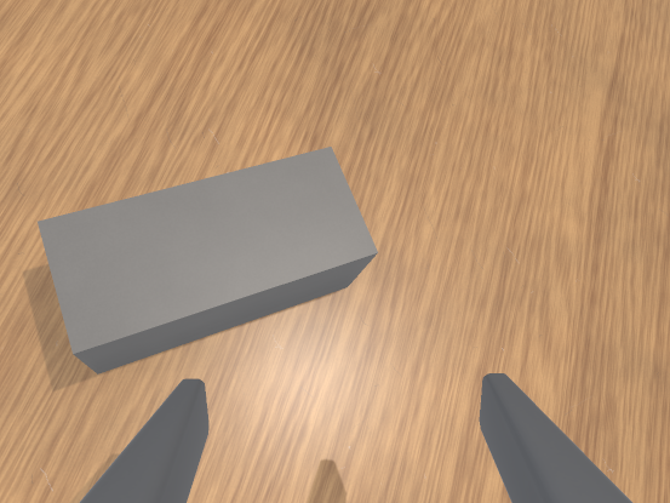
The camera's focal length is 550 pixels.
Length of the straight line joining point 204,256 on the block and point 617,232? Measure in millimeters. About 216 mm
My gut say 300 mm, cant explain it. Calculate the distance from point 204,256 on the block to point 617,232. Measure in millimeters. About 216 mm
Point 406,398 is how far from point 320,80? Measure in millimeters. About 160 mm
